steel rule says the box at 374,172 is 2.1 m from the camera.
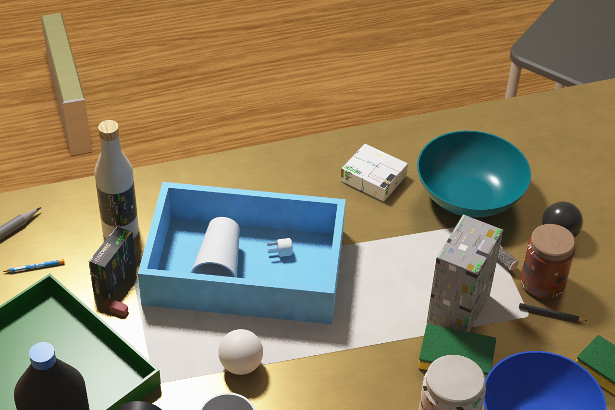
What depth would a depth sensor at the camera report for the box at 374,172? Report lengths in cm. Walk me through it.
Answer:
Depth ≈ 210.0 cm, as given
So the depth is 210.0 cm.
